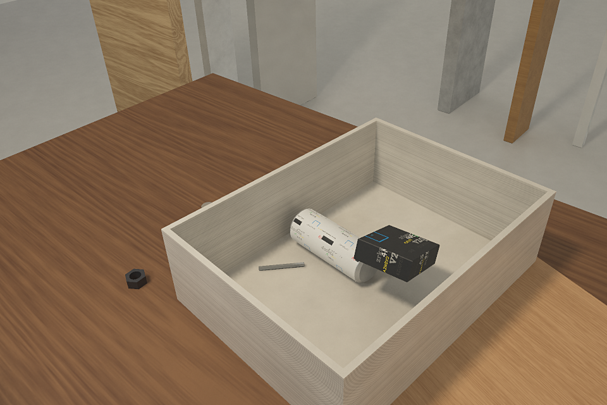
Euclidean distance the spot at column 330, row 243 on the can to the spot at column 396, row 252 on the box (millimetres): 118
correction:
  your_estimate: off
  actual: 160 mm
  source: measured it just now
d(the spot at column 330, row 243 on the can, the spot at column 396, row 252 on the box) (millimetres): 160
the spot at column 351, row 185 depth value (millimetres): 1206
